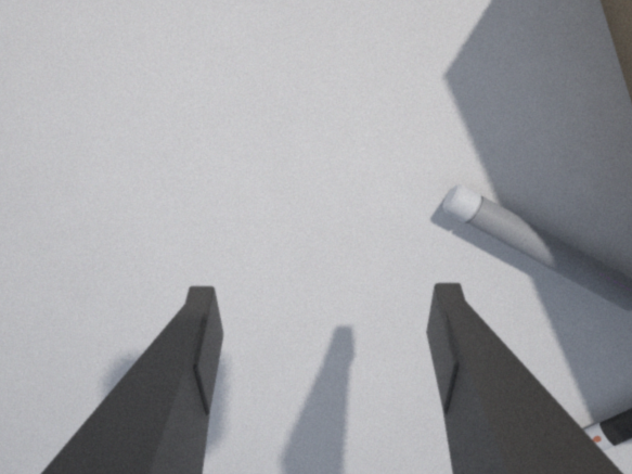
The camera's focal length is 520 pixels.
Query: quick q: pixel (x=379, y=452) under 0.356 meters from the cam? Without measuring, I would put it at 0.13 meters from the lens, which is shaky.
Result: yes
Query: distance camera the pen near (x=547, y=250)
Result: Around 0.167 meters.
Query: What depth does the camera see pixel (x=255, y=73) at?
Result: I'd say 0.168 meters.
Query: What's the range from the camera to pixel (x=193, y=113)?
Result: Roughly 0.178 meters from the viewpoint.
